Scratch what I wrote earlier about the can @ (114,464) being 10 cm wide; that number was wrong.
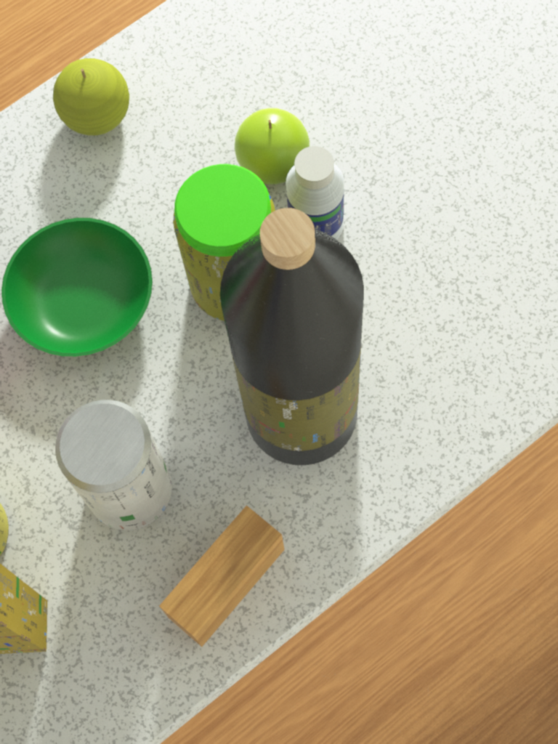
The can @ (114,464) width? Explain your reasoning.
Depth ≈ 83.6 cm
Endpoints: (73, 486), (156, 444)
Size in pixels = sqrt((156 - 73)^2 + (486 - 444)^2) = 93 px
Focal length ≈ 1230 px
Physical size = depth * size in pixels / focal length = 83.6 * 93 / 1230 = 6.3 cm
